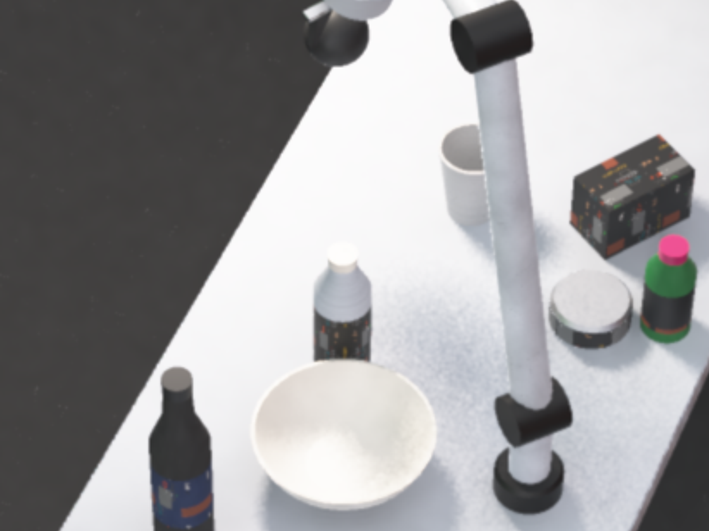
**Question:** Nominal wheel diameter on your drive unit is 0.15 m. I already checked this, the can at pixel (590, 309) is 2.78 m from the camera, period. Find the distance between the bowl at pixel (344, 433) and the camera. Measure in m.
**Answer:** 2.72

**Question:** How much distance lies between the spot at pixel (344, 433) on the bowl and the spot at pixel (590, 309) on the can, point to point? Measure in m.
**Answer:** 0.23

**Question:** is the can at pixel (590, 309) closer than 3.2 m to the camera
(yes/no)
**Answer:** Yes.

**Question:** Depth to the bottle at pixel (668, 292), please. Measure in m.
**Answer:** 2.75

